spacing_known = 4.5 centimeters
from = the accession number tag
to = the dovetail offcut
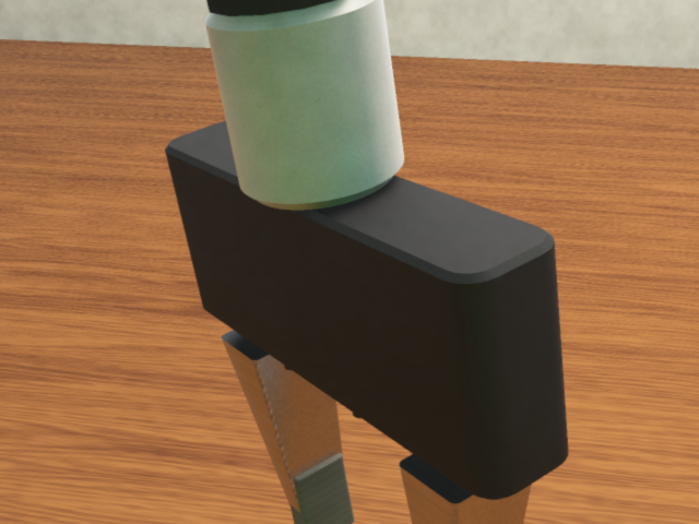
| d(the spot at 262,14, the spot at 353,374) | 9.1 centimeters |
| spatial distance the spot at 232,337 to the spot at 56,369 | 85 centimeters |
